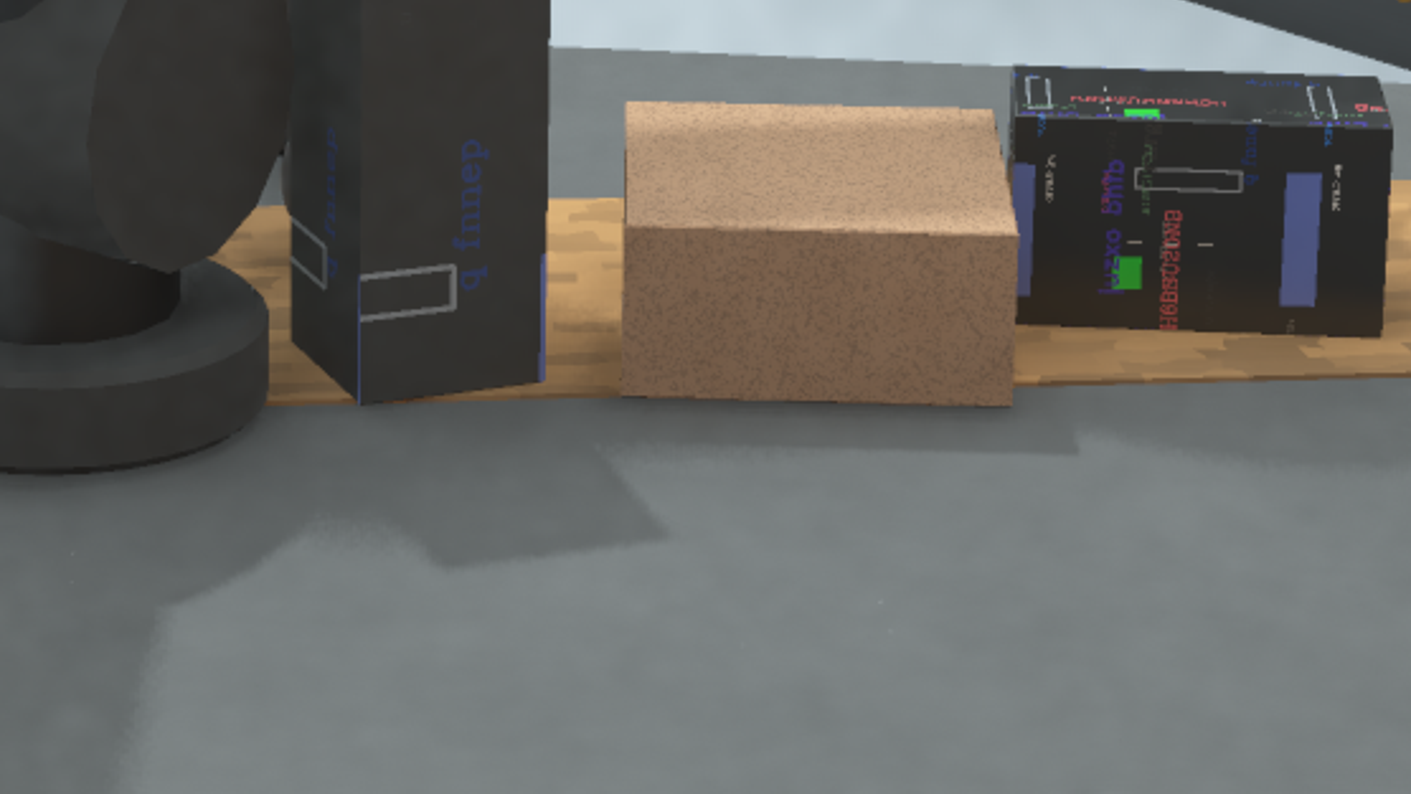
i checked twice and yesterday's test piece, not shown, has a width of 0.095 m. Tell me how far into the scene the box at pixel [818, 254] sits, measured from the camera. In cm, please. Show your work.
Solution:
True size ≈ 12.8 cm
Endpoints: (625, 250), (1015, 258)
Apparent size = √((1015 − 625)² + (258 − 250)²) = 390 px
Focal length ≈ 5490 px
Distance = focal length × true size ÷ apparent size = 5490 × 12.8 ÷ 390 = 180.2 cm
